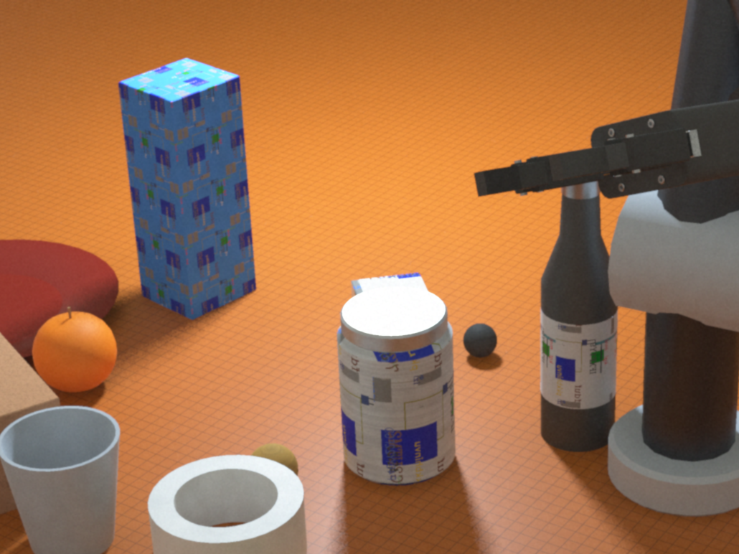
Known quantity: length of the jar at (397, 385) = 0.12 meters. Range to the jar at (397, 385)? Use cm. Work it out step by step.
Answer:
Actual size = 12.0 cm (as stated)
Edge pixels: (392, 287), (401, 485)
Size in the image = √((401 − 392)² + (485 − 287)²) = 198 px
Focal length ≈ 1820 px
Distance = focal length × actual size / size in the image = 1820 × 12.0 / 198 = 110.3 cm
